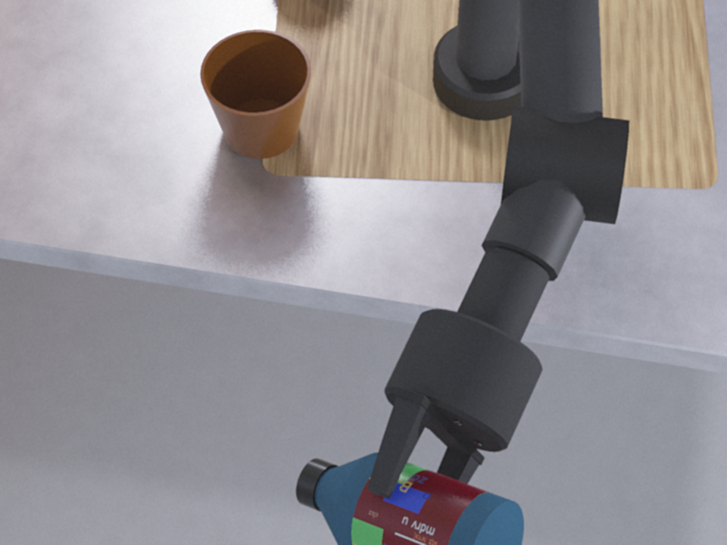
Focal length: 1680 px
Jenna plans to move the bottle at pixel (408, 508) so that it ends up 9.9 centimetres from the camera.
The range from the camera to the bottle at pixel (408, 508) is 95.8 centimetres.
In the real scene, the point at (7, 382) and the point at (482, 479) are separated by 61 centimetres, point to point.
